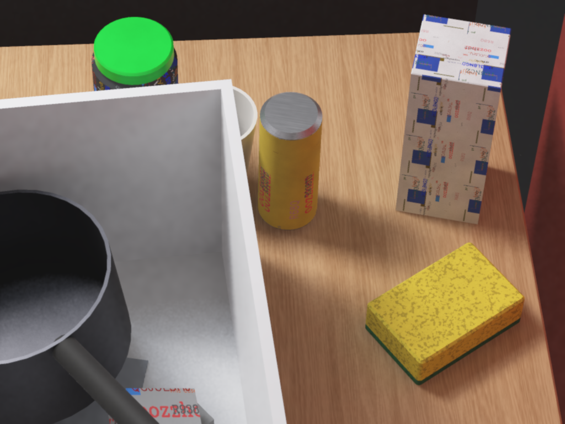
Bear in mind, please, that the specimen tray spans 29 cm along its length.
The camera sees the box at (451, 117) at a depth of 160 cm.
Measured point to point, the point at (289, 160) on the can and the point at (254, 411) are 24 cm apart.
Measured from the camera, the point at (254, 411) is 148 cm away.
